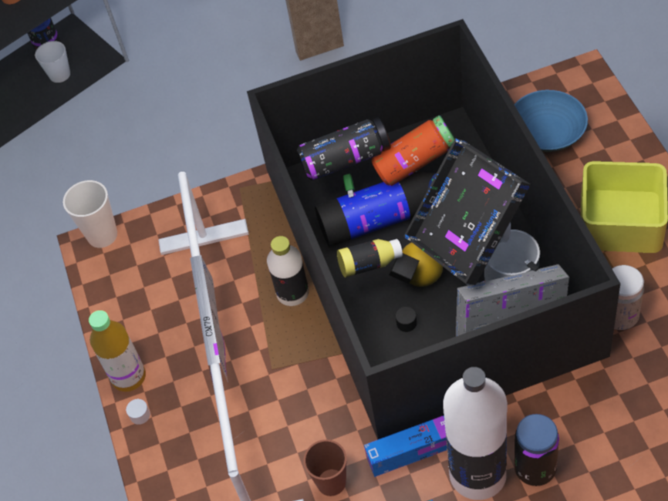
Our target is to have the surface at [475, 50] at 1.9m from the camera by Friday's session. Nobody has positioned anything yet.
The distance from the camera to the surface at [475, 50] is 2.09m.
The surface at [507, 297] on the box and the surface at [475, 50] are 0.45m apart.
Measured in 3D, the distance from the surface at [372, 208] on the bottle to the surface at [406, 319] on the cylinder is 0.21m.
